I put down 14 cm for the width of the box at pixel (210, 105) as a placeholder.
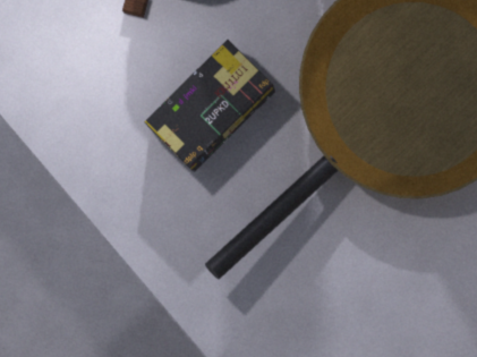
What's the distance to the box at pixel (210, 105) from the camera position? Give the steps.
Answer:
Physical size ≈ 7.3 cm
Opposite edges: (185, 80), (235, 130)
Apparent size = √((235 - 185)² + (130 - 80)²) = 71 px
Focal length ≈ 2430 px
Depth = focal length × physical size / apparent size = 2430 × 7.3 / 71 = 249.8 cm
